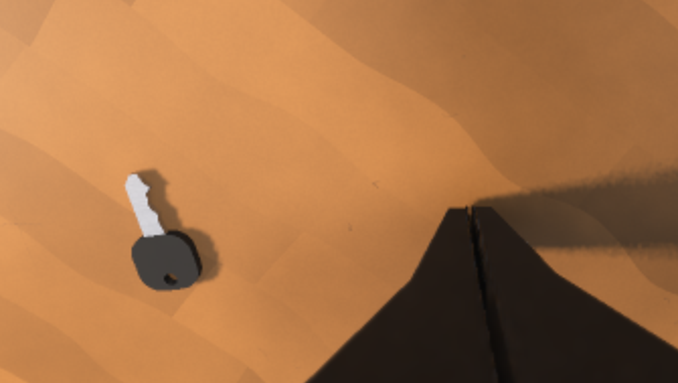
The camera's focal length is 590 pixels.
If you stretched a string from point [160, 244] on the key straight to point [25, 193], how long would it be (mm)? Approximately 41 mm.
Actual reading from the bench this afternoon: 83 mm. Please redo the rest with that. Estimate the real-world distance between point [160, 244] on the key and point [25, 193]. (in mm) 83 mm.
